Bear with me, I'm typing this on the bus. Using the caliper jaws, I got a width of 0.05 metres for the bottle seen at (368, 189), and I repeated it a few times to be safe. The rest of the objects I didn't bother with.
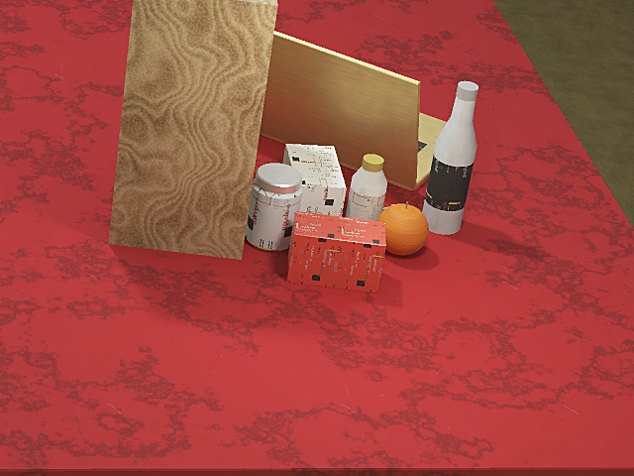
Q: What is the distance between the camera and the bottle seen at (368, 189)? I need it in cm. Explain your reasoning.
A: Actual size = 5.0 cm (from the question)
Edges: (350, 184), (386, 190)
Size in the image = √((386 − 350)² + (190 − 184)²) = 36 px
Focal length ≈ 1940 px
Depth = focal length × actual size / size in the image = 1940 × 5.0 / 36 = 269.4 cm
